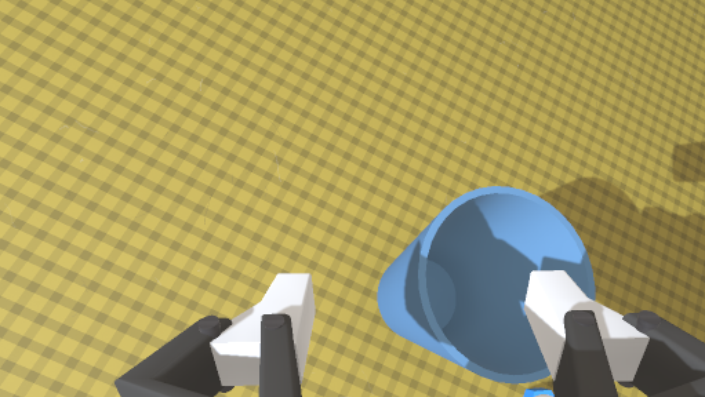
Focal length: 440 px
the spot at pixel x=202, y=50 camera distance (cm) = 29.1
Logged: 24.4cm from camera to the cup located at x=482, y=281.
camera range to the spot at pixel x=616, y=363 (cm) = 9.8
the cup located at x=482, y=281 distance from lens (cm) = 24.4
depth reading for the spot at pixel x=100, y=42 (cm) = 28
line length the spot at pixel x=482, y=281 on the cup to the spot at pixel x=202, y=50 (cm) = 22.4
